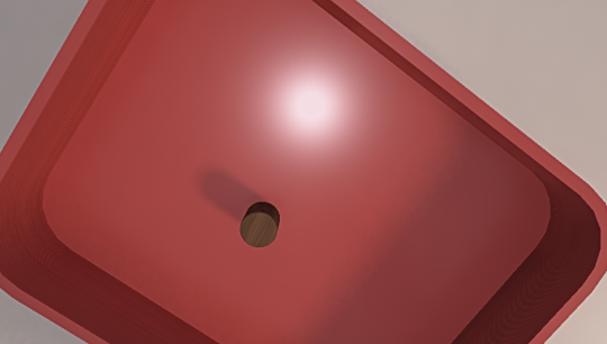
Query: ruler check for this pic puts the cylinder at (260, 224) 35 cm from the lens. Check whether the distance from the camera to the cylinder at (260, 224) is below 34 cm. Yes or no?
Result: No
